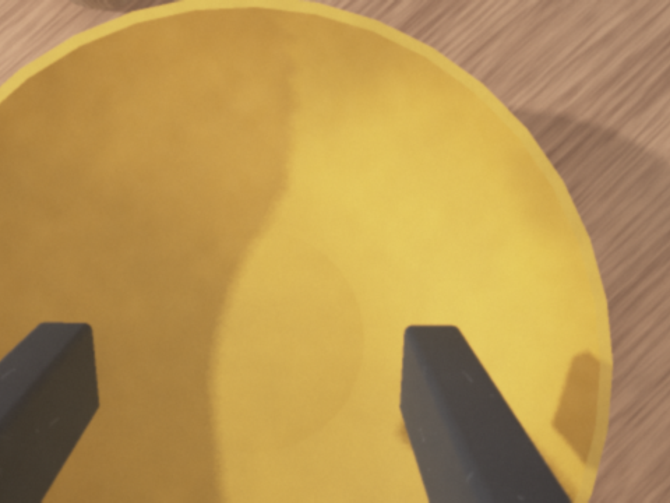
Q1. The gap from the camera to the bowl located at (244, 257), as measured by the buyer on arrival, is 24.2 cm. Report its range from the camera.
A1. 24.2 cm

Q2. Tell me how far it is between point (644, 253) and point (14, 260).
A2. 25.1 cm

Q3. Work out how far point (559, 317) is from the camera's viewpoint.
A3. 20.5 cm

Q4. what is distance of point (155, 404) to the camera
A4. 23.5 cm

